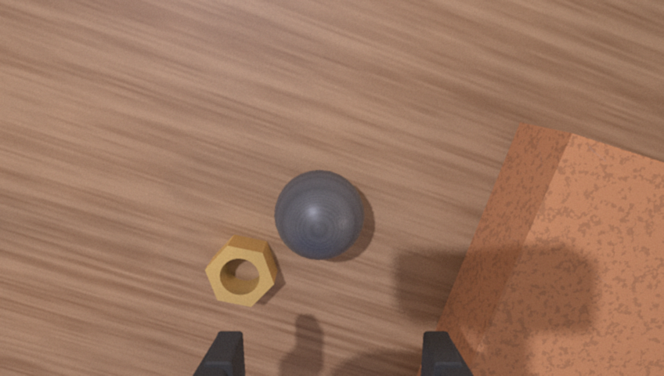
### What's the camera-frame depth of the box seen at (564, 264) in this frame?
151mm

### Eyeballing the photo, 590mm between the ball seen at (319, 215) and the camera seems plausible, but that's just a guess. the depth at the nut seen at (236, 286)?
188mm

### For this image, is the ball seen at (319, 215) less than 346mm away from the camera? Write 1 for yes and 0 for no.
1

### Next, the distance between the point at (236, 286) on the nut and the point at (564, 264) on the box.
131mm

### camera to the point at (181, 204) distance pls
185mm

